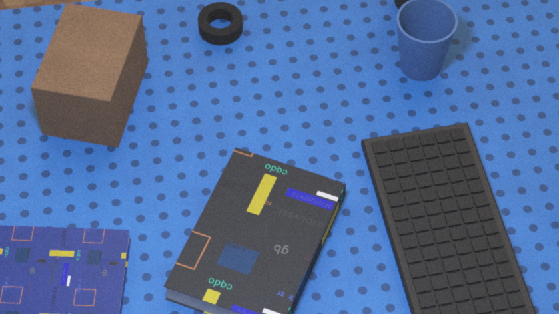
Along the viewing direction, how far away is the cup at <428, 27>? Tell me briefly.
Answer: About 1.58 meters from the camera.
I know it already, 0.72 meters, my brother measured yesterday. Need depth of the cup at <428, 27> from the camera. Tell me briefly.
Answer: That's given as 0.72 meters.
